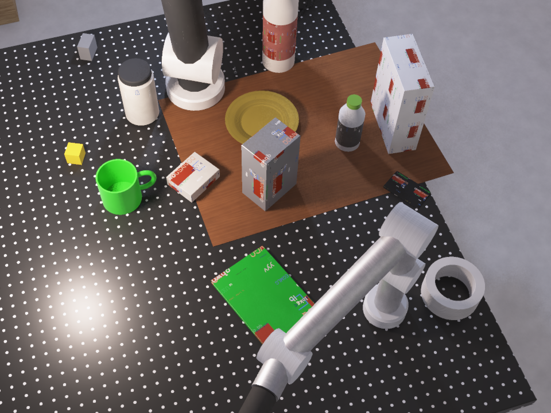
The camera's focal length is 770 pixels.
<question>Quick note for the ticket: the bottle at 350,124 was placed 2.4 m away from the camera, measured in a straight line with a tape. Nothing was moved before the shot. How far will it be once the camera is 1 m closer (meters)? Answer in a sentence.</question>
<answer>That would be 1.4 m.</answer>
